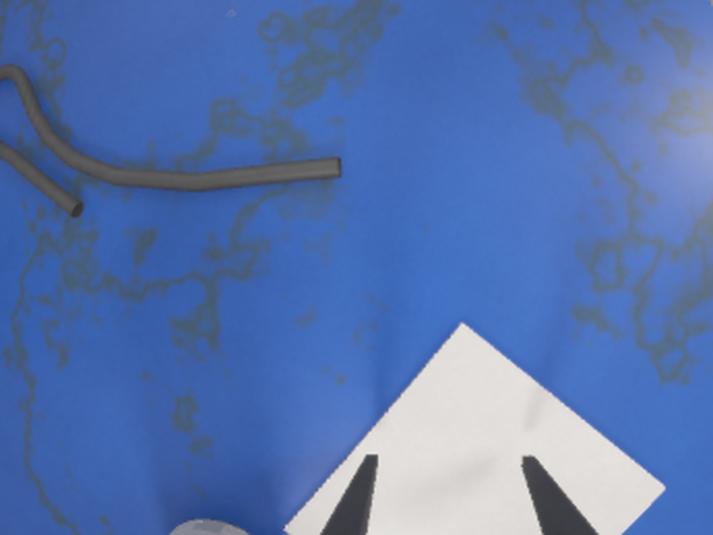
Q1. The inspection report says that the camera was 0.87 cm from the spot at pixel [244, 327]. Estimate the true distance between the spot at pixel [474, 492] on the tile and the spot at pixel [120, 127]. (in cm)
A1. 18.3 cm

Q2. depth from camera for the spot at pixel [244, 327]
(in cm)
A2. It looks closer to 16.5 cm, so I'd double-check that 0.87 cm.

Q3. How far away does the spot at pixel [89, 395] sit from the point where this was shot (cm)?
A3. 17.8 cm

